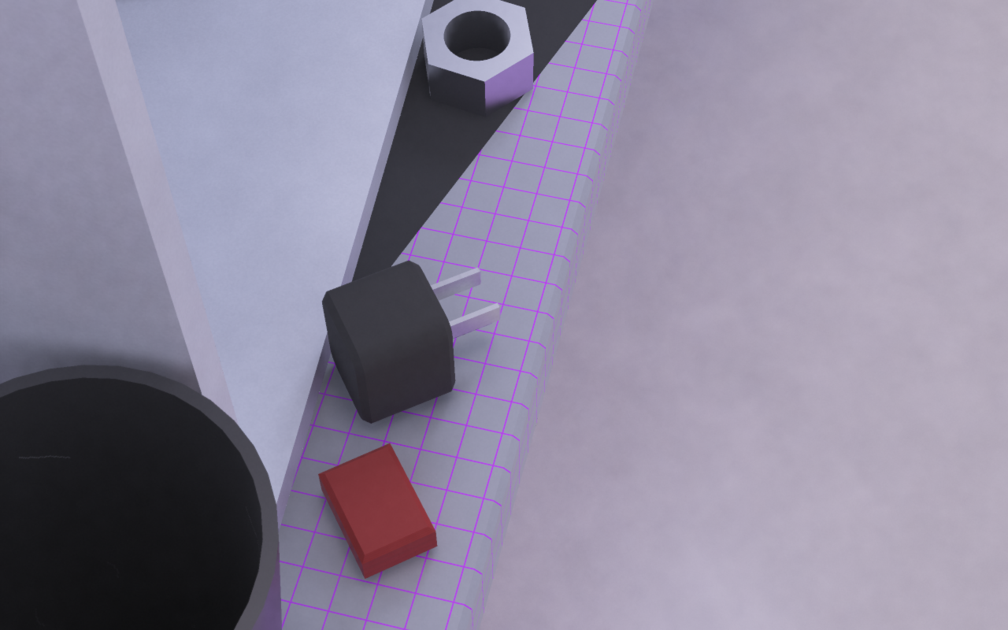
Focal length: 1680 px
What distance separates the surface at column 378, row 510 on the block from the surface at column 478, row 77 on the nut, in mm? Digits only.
143
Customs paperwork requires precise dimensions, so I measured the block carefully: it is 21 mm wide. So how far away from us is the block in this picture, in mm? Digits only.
428
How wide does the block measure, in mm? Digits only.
21
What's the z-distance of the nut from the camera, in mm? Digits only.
499
